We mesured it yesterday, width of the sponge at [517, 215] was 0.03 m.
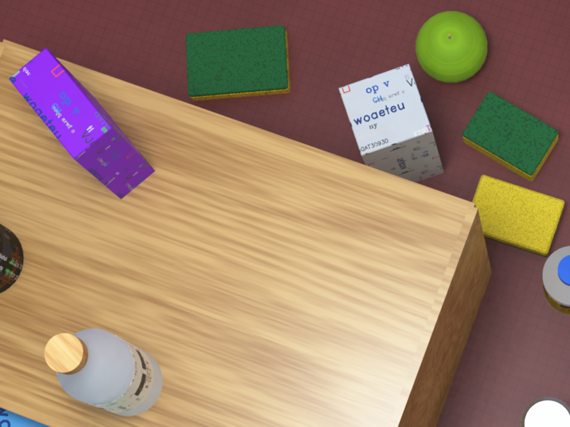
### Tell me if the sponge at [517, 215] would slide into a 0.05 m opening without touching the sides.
Yes

